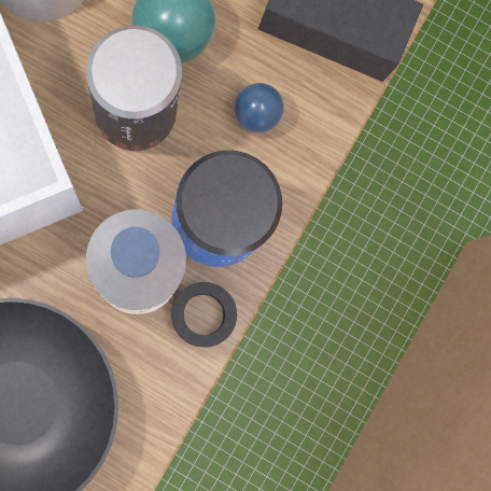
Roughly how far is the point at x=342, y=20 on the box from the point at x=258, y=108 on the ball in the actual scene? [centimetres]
9.2 cm.
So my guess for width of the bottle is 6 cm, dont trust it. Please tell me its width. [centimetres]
6.6 cm.
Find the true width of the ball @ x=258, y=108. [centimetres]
3.8 cm.
